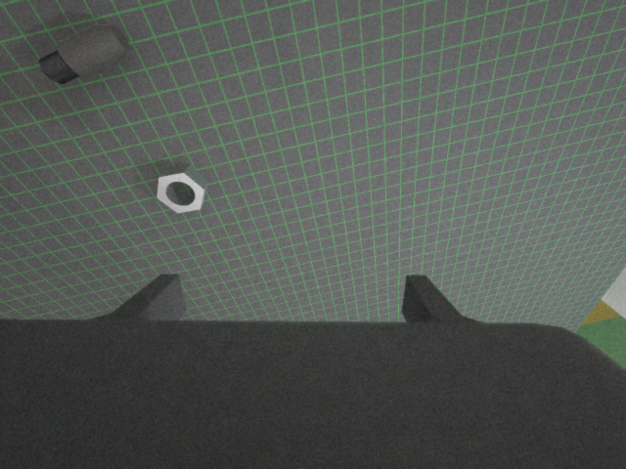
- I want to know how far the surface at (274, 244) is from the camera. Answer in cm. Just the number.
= 21.6
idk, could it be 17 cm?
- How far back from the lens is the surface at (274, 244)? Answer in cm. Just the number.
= 21.6
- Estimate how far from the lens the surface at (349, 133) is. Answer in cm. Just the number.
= 17
